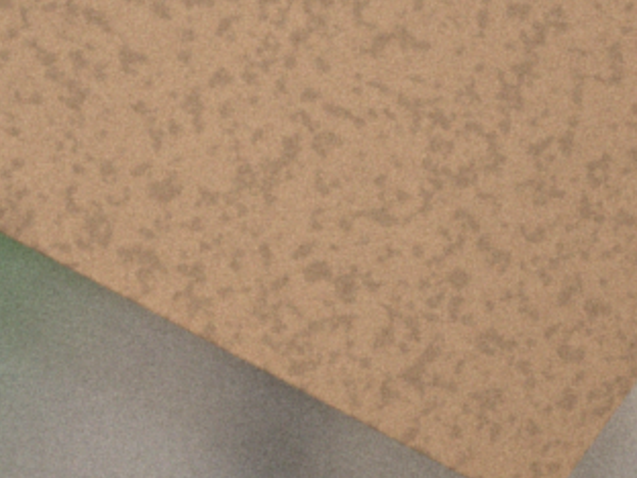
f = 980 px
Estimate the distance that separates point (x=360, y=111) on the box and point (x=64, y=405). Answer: Taking depth into account, point (x=360, y=111) on the box and point (x=64, y=405) are 12.7 cm apart.
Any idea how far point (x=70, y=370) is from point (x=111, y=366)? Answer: Measured point to point, point (x=70, y=370) and point (x=111, y=366) are 1.2 cm apart.
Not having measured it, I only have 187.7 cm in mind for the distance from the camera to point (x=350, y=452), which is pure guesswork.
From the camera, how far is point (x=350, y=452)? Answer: The scene depth at point (x=350, y=452) is 29.4 cm.
